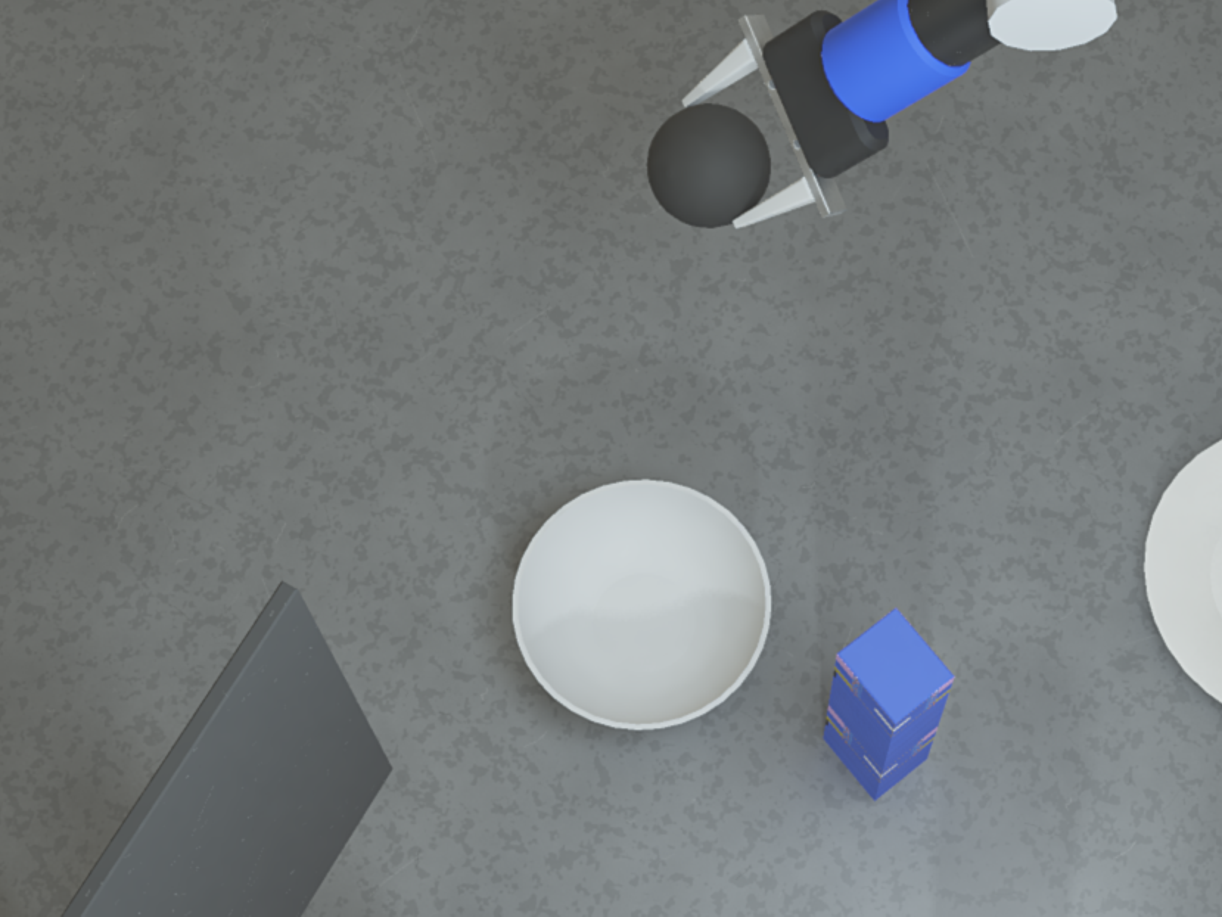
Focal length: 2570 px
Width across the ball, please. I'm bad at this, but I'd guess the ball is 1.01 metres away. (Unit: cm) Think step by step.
Depth ≈ 135.5 cm
Edges: (647, 165), (770, 165)
Apparent size = 770 - 647 = 123 px
Physical size = depth · apparent size / focal length = 135.5 · 123 / 2570 = 6.5 cm
